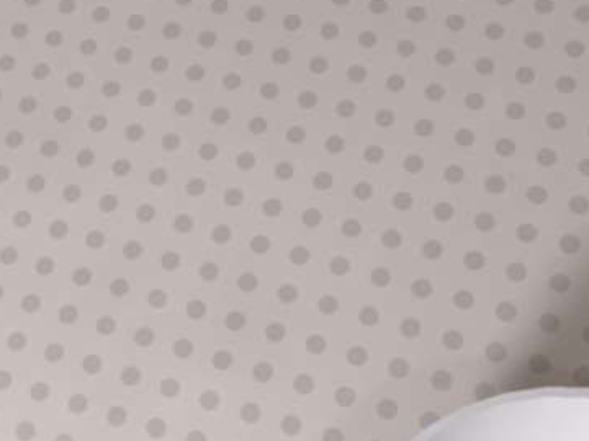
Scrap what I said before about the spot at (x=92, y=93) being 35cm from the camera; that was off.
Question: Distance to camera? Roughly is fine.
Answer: Roughly 41cm.

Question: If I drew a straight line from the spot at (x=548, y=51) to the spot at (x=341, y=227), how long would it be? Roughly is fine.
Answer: That's roughly 11cm.

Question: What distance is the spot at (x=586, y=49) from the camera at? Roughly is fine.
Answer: 41cm, roughly.

